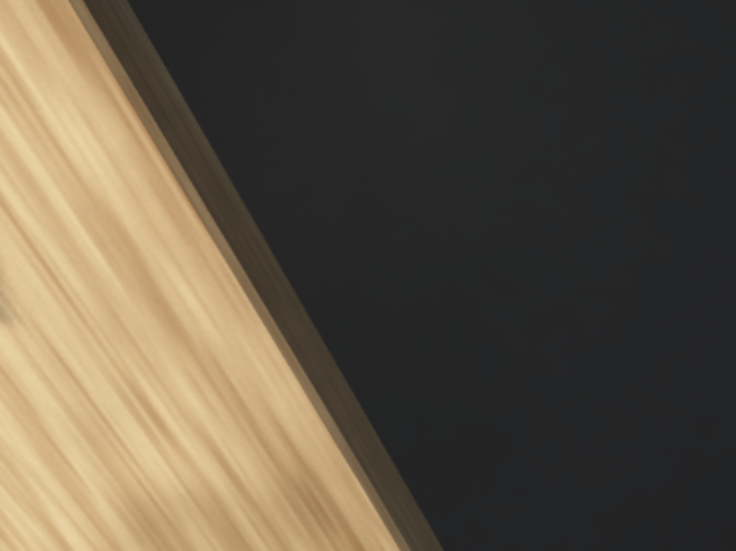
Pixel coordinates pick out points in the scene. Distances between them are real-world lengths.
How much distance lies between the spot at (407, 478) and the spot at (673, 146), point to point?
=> Approximately 28.9 inches.
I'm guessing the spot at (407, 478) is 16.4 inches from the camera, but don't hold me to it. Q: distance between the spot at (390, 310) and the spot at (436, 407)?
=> Approximately 8.1 inches.
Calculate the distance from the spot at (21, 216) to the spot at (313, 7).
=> Approximately 35.7 inches.
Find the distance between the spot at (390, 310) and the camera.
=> Approximately 44 inches.
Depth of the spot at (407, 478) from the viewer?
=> Approximately 48.1 inches.
